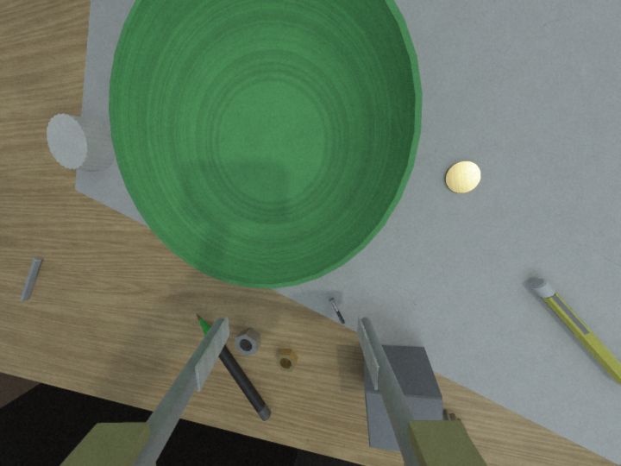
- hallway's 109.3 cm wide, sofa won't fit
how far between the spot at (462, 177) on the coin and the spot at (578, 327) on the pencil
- About 11.7 cm
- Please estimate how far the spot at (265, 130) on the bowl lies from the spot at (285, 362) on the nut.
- About 19.4 cm
